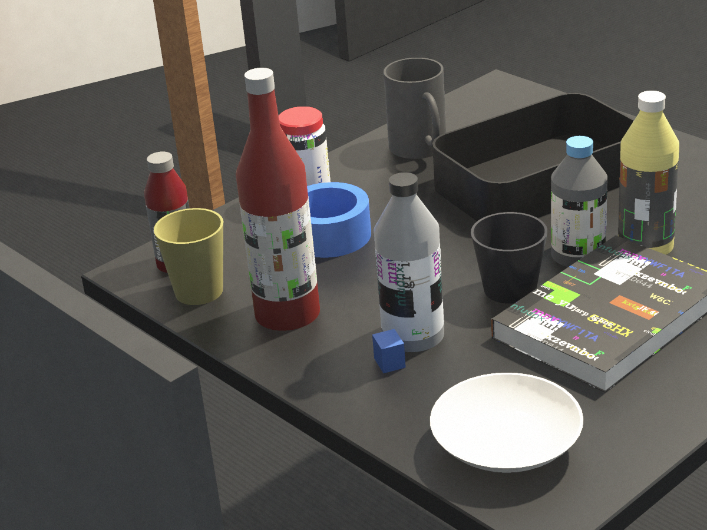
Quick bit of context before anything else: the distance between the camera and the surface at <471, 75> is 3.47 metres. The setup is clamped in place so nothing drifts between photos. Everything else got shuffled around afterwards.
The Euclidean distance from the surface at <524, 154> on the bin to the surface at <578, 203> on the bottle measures 0.28 metres.
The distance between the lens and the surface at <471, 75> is 3.47 metres.
